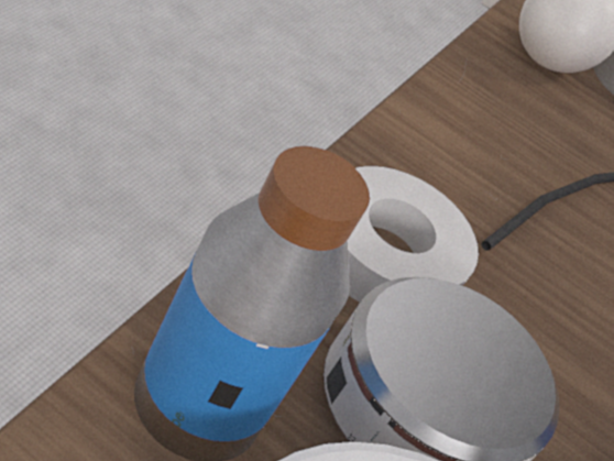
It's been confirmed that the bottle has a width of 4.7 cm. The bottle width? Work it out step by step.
Real size = 4.7 cm (your figure)
Answer: 4.7 cm
